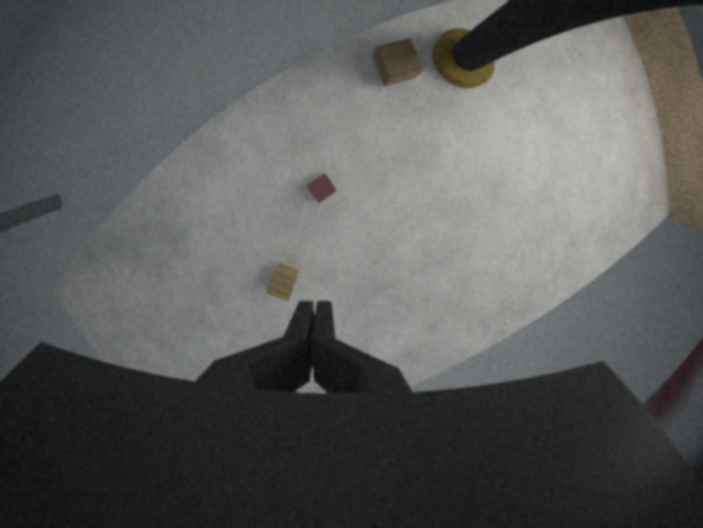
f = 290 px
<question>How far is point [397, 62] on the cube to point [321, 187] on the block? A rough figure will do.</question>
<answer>around 18 centimetres</answer>
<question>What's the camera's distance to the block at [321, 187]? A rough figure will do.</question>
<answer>around 35 centimetres</answer>
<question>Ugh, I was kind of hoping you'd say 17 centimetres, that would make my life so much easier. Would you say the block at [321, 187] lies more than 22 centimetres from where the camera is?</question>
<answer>yes</answer>
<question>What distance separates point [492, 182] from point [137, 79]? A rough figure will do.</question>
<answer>around 159 centimetres</answer>
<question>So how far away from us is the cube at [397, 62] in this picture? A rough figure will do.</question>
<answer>around 28 centimetres</answer>
